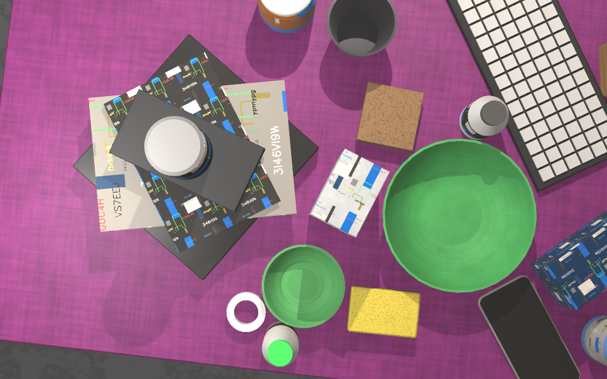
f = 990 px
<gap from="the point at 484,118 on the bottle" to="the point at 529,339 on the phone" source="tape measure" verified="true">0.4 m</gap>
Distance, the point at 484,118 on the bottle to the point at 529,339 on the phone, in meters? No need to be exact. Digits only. 0.4
